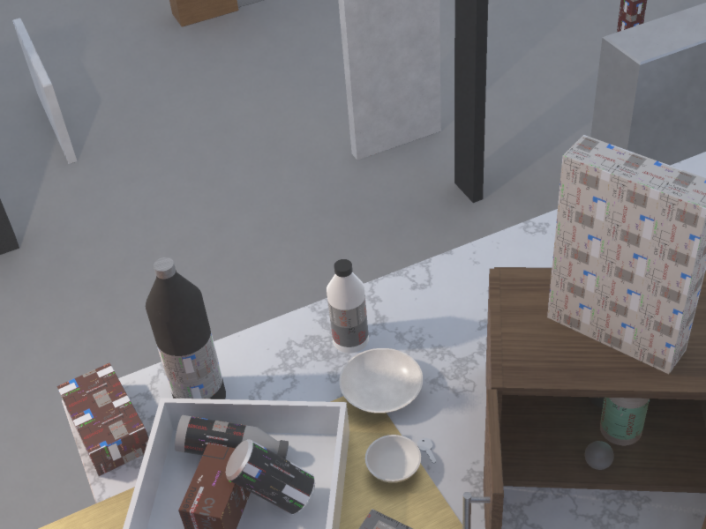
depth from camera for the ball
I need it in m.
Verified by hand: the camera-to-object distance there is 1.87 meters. Seen from the camera, the ball lies at a depth of 1.87 meters.
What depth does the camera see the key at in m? The z-distance from the camera to the key is 1.99 meters.
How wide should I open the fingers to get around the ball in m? Width-wise, the ball comes in at 0.05 meters.
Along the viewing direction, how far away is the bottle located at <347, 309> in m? The depth of the bottle located at <347, 309> is 2.1 meters.
